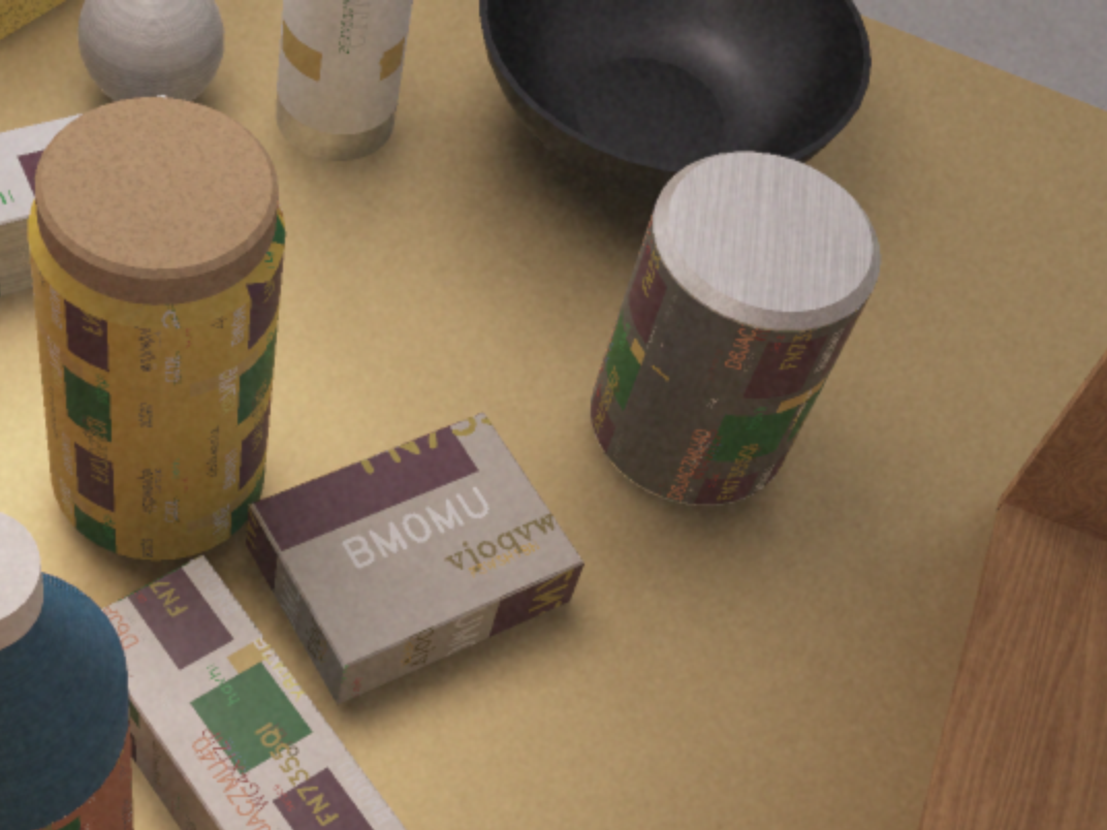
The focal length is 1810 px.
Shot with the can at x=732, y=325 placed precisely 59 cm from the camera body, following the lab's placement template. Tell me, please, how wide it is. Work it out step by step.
Distance from the camera = 59.0 cm, as given
Edge pixels: (631, 280), (826, 378)
Apparent size = sqrt((826 - 631)^2 + (378 - 280)^2) = 218 px
True size = distance from the camera * apparent size / focal length = 59.0 * 218 / 1810 = 7.1 cm
